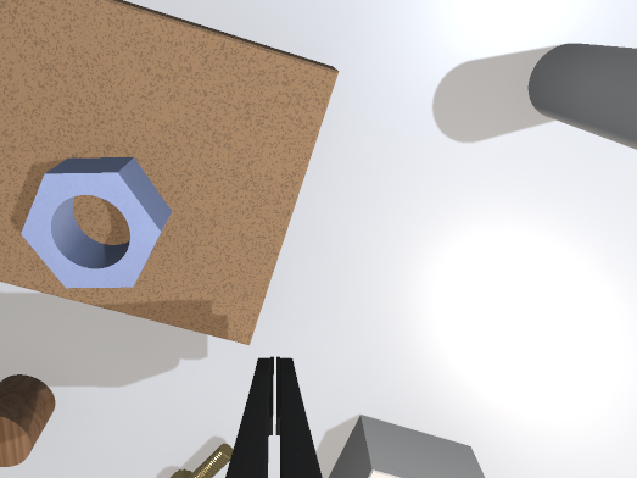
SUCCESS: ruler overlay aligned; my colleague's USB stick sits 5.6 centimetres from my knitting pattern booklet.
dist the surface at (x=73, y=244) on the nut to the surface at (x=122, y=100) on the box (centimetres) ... 5
